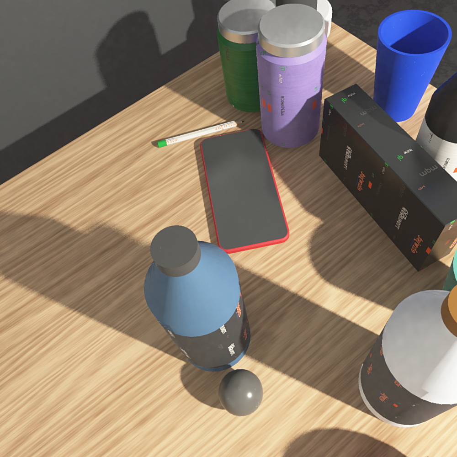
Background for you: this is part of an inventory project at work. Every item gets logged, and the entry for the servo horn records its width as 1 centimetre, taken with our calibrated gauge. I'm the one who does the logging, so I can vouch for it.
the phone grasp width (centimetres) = 8
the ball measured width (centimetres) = 4
